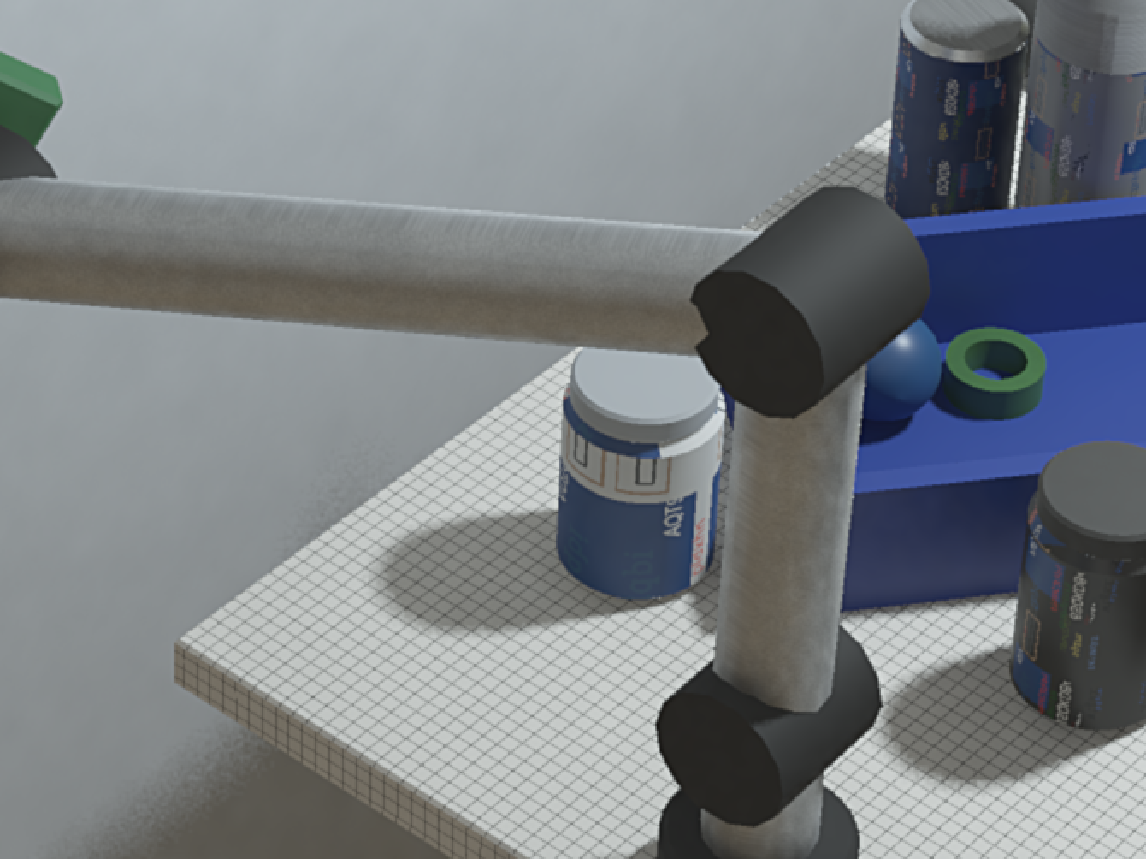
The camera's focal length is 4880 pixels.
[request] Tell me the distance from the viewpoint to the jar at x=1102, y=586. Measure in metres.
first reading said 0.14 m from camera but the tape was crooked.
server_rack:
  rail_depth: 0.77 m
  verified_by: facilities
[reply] 2.21 m
